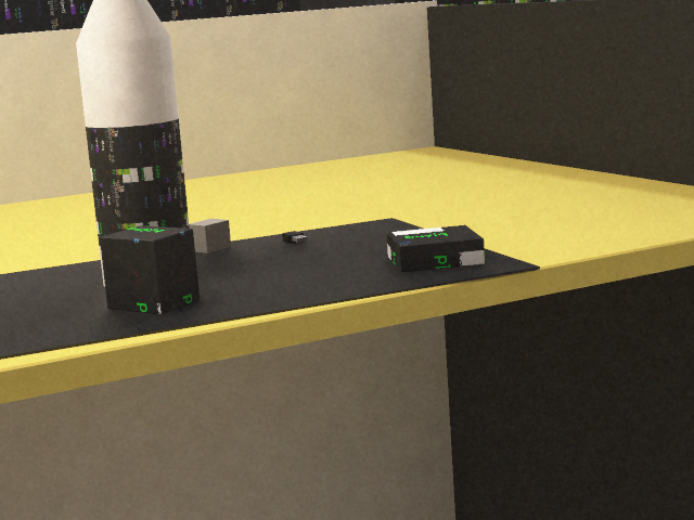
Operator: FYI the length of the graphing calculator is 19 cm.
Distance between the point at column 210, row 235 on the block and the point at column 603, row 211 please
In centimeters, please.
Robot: 44.4
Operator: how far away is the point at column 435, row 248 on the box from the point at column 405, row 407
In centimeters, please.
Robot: 101.4
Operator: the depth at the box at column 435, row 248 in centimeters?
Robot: 119.7
